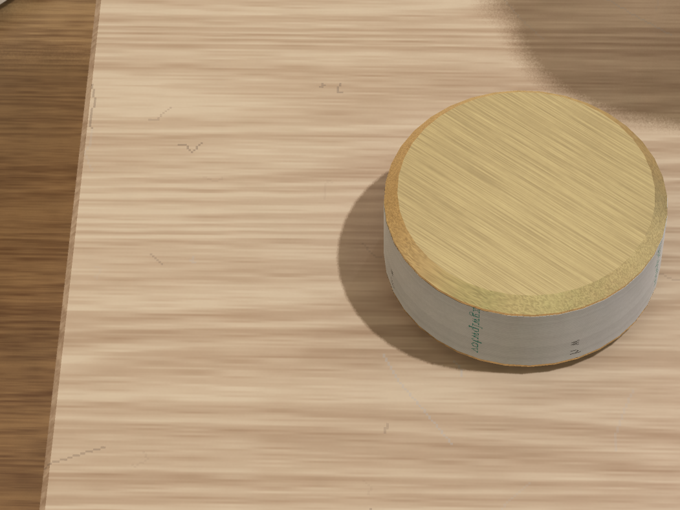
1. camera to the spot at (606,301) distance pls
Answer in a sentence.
It's about 75.3 cm away.
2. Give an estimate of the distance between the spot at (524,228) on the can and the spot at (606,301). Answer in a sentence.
The distance is about 3.3 cm.
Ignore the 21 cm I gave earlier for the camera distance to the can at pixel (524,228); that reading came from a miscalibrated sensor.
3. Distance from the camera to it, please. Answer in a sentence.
It's 76.1 cm away.
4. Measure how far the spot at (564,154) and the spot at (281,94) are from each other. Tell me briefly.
About 10.9 cm, straight-line.
